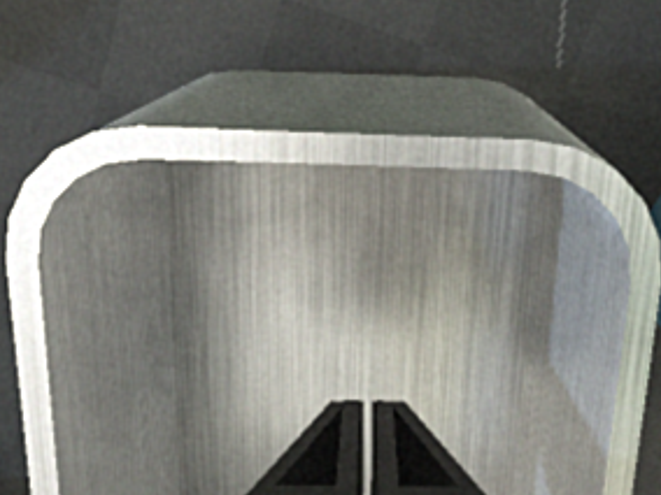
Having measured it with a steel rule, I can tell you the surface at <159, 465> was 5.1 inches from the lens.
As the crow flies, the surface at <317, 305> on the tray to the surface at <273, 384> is 0.7 inches.
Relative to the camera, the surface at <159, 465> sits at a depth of 5.1 inches.
